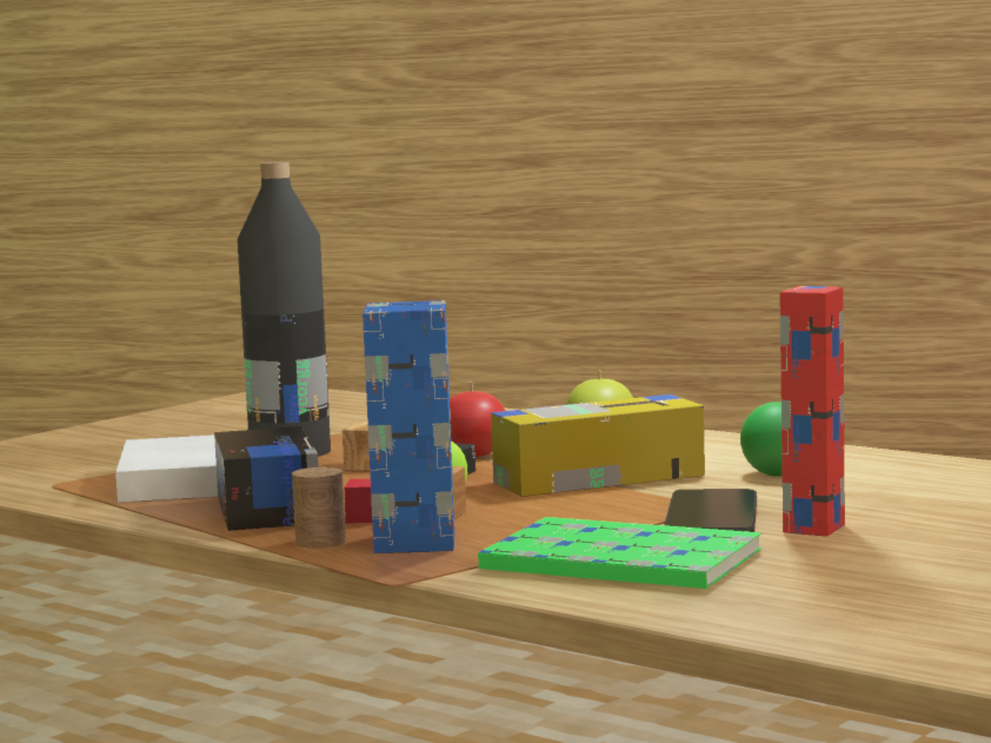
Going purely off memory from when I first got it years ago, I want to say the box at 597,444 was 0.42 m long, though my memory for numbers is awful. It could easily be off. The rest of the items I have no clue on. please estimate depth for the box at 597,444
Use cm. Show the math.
Physical size ≈ 20.6 cm
Endpoints: (492, 456), (703, 434)
Size in pixels = √((703 − 492)² + (456 − 434)²) = 212 px
Focal length ≈ 2040 px
Depth = focal length × physical size ÷ size in pixels = 2040 × 20.6 ÷ 212 = 198.2 cm
